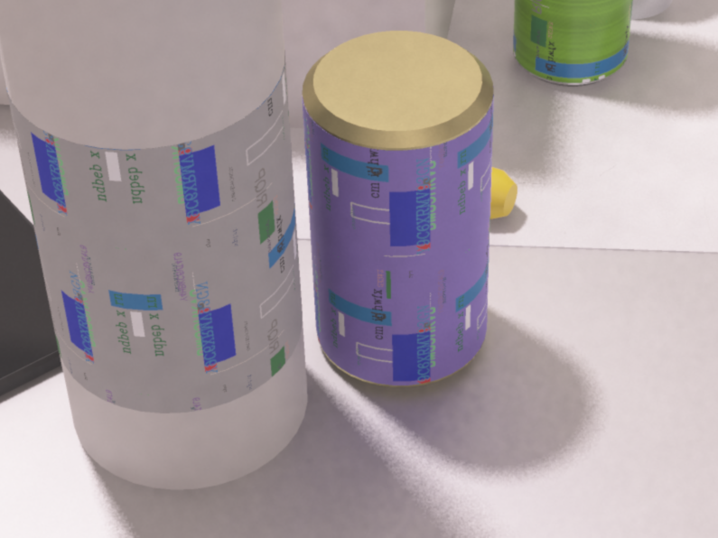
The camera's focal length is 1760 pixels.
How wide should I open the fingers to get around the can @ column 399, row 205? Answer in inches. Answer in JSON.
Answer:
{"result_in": 2.5}
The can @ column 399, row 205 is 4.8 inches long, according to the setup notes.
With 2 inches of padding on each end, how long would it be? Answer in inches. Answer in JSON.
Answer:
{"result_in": 8.8}
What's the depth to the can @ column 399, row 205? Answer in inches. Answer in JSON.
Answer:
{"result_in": 21.6}
